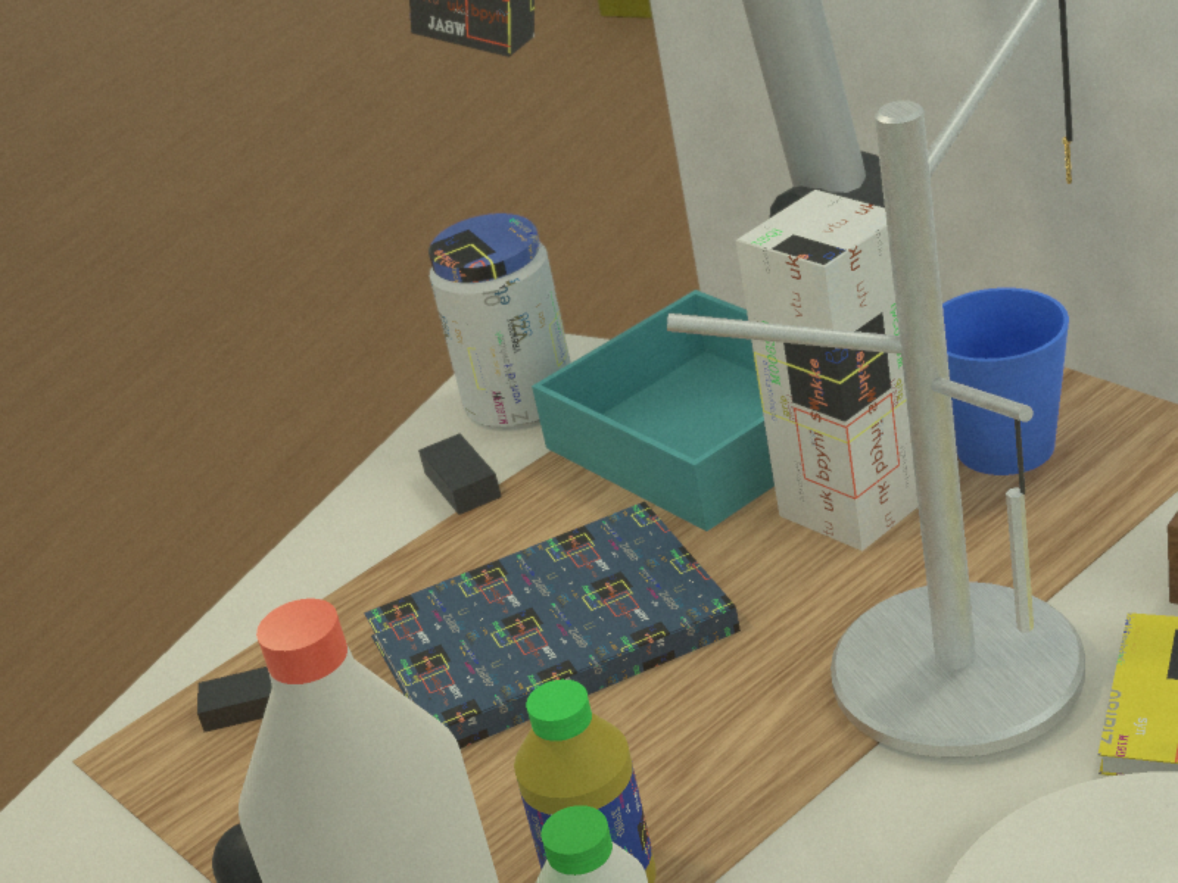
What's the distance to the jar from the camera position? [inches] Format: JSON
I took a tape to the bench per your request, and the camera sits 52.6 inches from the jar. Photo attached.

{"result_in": 52.6}

